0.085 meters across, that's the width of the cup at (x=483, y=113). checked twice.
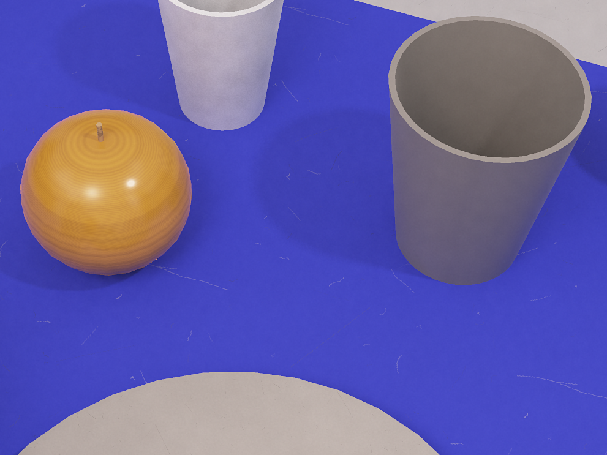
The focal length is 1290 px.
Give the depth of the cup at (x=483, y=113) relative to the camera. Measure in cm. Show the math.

True span = 8.5 cm (from the question)
Edges: (390, 104), (551, 189)
Span in the image = √((551 - 390)² + (189 - 104)²) = 182 px
Depth = focal length · true span / span in the image = 1290 · 8.5 / 182 = 60.2 cm
